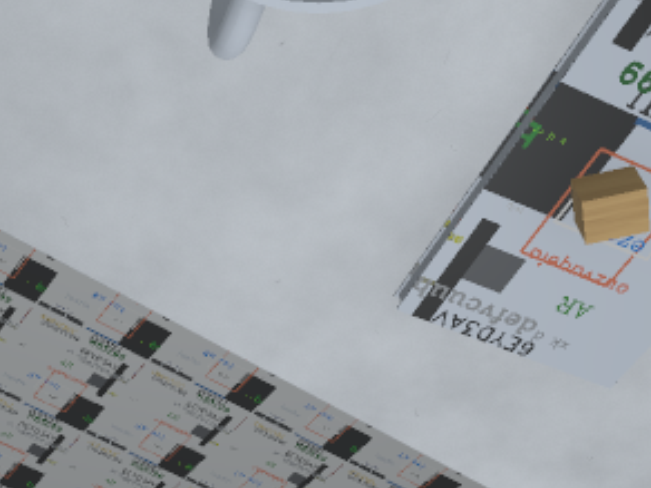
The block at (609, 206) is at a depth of 40.1cm.
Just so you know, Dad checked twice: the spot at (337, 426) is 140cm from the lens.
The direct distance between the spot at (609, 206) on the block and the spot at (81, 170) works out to 20.8cm.
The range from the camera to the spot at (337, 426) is 140cm.
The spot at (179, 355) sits 130.1cm from the camera.
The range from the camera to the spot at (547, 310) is 43.5cm.
